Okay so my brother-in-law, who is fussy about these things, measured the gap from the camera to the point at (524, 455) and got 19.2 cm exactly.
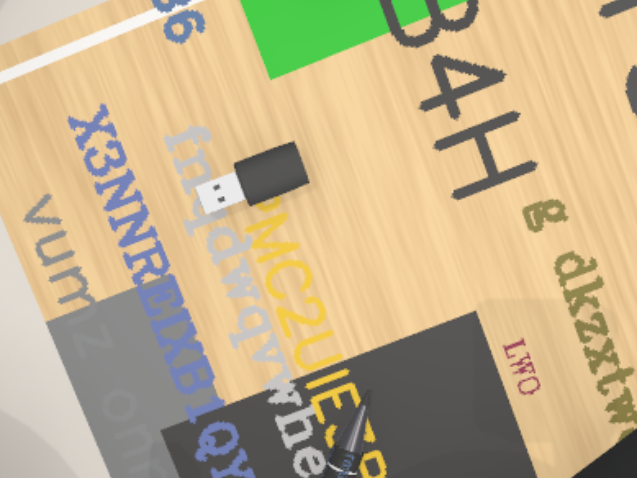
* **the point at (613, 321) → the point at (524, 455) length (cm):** 3.8
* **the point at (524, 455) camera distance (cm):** 19.2
